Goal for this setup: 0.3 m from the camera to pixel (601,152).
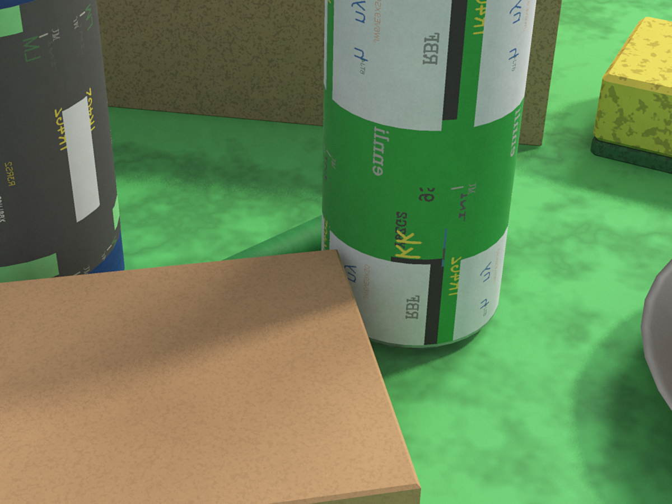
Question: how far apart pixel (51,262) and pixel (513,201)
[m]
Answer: That's roughly 0.16 m.

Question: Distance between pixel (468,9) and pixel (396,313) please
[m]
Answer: It's about 0.09 m.

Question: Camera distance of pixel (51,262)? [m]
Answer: It's about 0.319 m away.

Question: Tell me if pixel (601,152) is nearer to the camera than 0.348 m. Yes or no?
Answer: No

